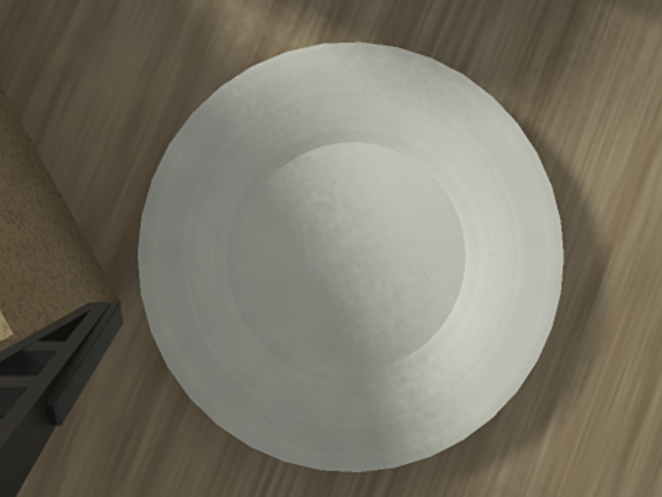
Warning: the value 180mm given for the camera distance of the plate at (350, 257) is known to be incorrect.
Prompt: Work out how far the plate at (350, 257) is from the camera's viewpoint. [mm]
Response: approximately 224mm

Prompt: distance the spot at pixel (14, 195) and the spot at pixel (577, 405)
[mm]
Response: approximately 207mm

